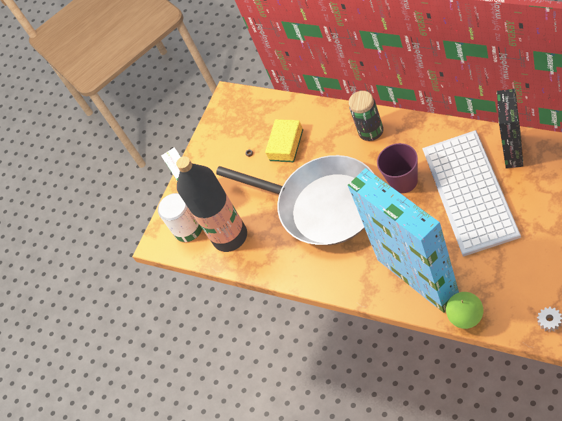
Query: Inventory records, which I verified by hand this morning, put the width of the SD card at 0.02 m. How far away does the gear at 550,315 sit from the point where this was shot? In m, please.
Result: ~1.97 m
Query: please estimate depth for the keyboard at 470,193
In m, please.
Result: ~2.16 m
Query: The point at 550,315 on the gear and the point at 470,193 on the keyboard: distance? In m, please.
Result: ~0.34 m
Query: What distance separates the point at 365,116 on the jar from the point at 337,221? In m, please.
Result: ~0.25 m
